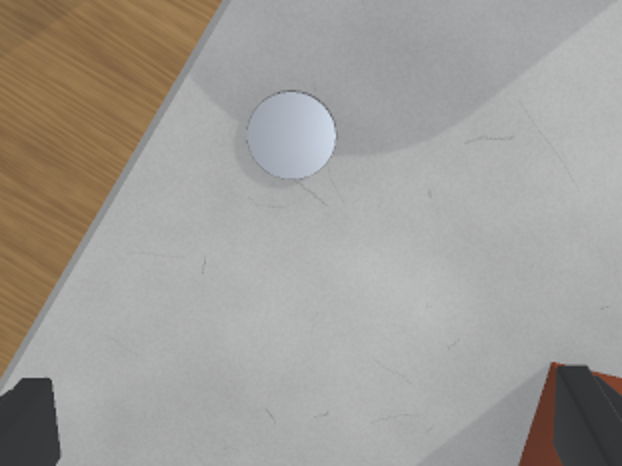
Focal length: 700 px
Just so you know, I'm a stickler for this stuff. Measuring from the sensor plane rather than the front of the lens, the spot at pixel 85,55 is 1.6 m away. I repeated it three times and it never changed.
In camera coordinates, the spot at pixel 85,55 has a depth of 1.6 m.
